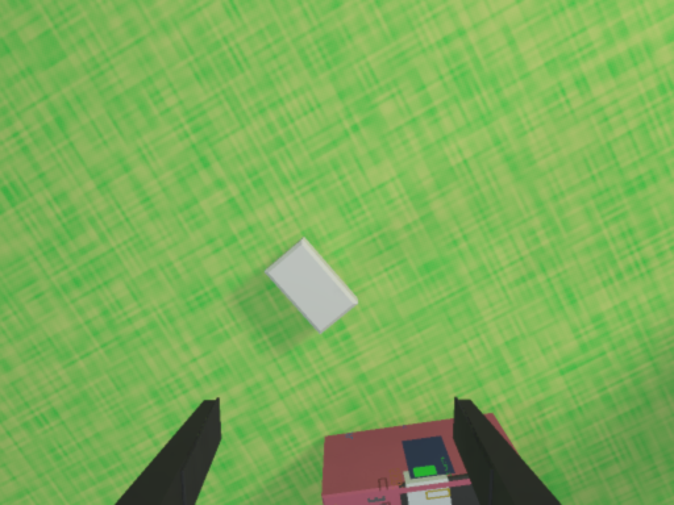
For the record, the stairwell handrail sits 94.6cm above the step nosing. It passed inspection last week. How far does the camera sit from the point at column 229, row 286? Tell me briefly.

Close to 21.7cm.

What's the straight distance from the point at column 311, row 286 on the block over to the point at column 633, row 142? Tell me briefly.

They're about 14.9cm apart.

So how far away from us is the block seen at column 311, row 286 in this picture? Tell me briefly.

That's 20.6cm.

